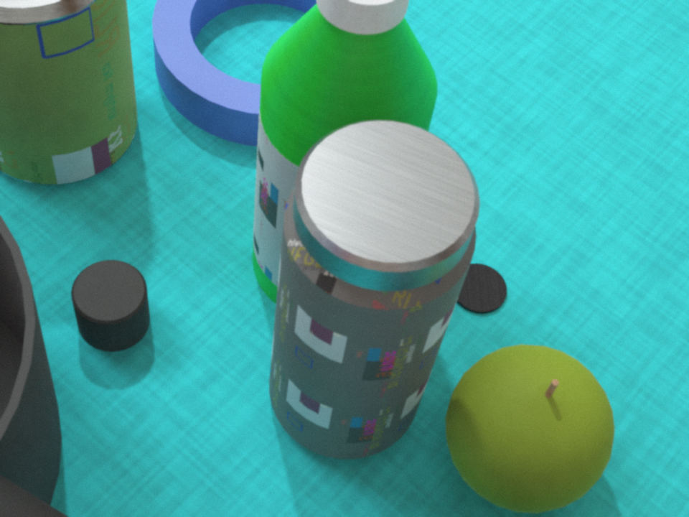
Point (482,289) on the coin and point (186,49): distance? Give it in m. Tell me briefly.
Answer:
The 3D distance between point (482,289) on the coin and point (186,49) comes to 0.178 metres.
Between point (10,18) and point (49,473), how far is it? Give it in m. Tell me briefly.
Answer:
The direct distance between point (49,473) and point (10,18) works out to 0.169 metres.
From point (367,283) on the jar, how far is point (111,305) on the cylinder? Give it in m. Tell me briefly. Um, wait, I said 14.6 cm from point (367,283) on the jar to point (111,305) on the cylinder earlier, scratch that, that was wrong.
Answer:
From point (367,283) on the jar to point (111,305) on the cylinder it is 0.15 metres.
